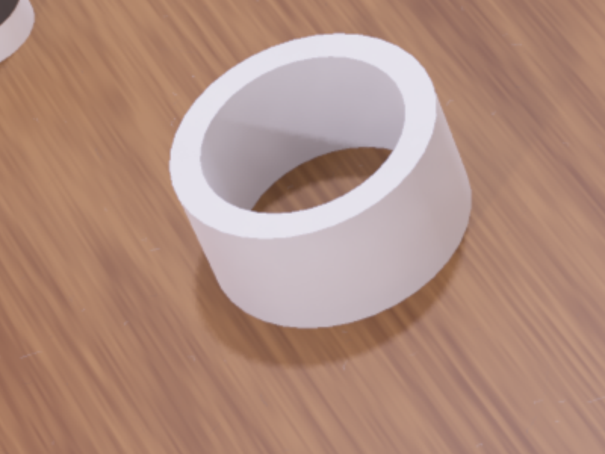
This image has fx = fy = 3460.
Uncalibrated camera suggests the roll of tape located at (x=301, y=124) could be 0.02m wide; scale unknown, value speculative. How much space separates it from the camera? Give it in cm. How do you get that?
Actual size ≈ 9.6 cm
Edge pixels: (198, 239), (446, 123)
Size in the image = √((446 - 198)² + (239 - 123)²) = 274 px
Depth = focal length · actual size / size in the image = 3460 · 9.6 / 274 = 121.2 cm
